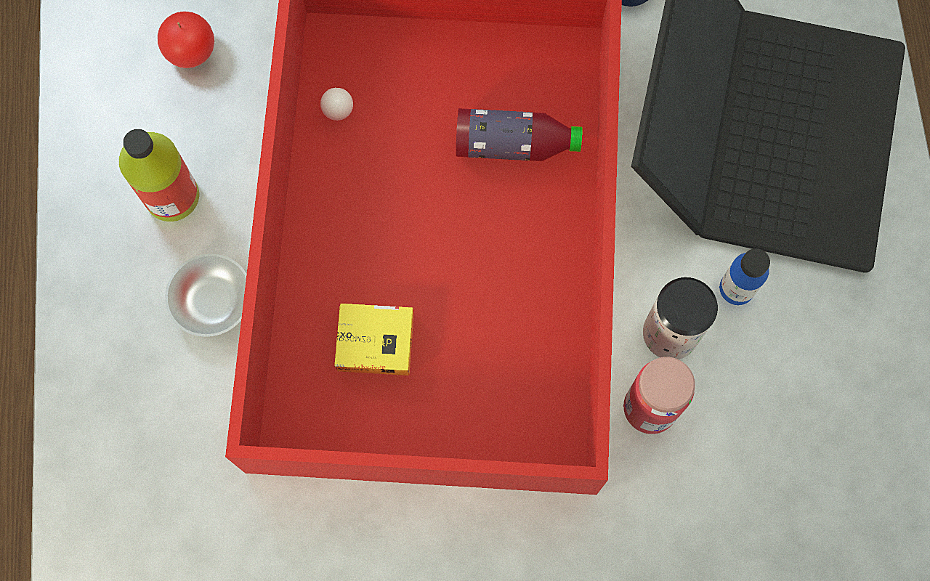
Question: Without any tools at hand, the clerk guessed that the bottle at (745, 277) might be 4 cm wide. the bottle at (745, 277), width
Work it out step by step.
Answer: Depth ≈ 138.8 cm
Endpoints: (731, 265), (760, 287)
Span in pixels = √((760 - 731)² + (287 - 265)²) = 36 px
Focal length ≈ 1230 px
True span = depth × span in pixels / focal length = 138.8 × 36 / 1230 = 4.1 cm
